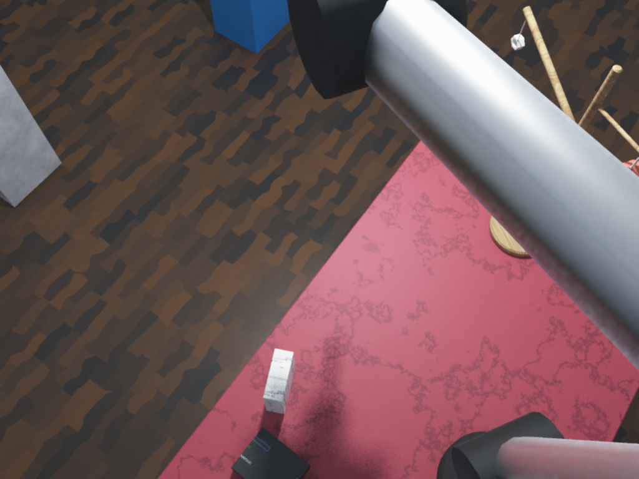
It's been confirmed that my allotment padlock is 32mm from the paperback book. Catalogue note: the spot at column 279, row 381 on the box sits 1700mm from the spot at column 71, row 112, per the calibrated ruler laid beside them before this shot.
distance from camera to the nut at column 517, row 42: 1102mm
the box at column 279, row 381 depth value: 1058mm
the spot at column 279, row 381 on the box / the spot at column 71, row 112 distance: 1700mm
